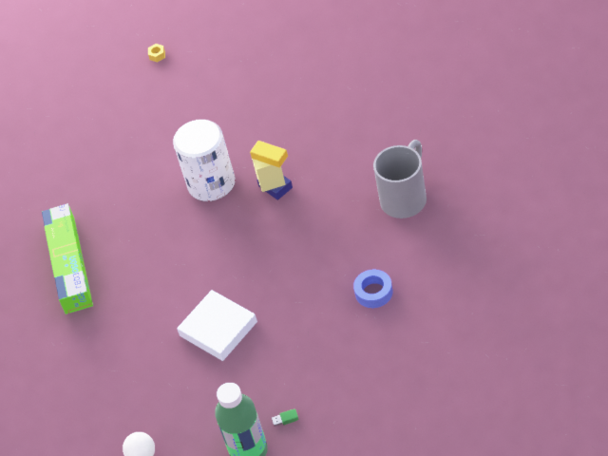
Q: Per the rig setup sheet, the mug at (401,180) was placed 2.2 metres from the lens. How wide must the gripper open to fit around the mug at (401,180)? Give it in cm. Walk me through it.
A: Distance ≈ 220.0 cm (given)
Opposite edges: (377, 182), (423, 177)
Span in the image = √((423 - 377)² + (182 - 177)²) = 46 px
Focal length ≈ 1570 px
Actual span = distance × span in the image / focal length = 220.0 × 46 / 1570 = 6.4 cm
